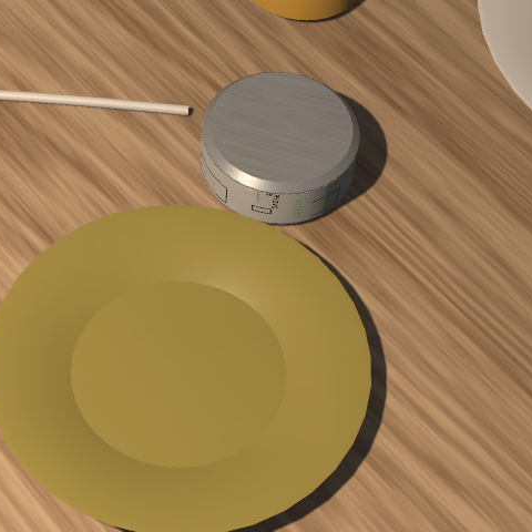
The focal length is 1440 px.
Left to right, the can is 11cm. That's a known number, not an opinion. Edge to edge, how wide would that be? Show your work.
Real span ≈ 11.0 cm (as stated)
There's nothing to calculate: the width is 11.0 cm.
